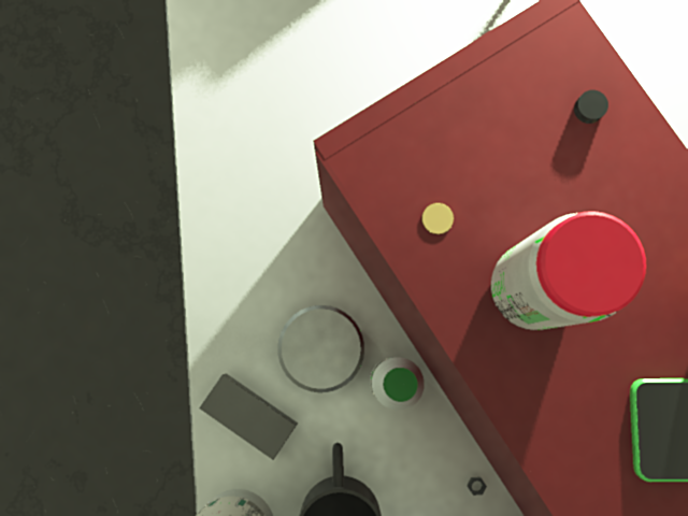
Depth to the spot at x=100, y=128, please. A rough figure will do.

1.51 m

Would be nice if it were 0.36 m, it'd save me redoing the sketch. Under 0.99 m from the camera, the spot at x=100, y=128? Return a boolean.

false

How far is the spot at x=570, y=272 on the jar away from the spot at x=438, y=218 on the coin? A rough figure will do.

0.16 m

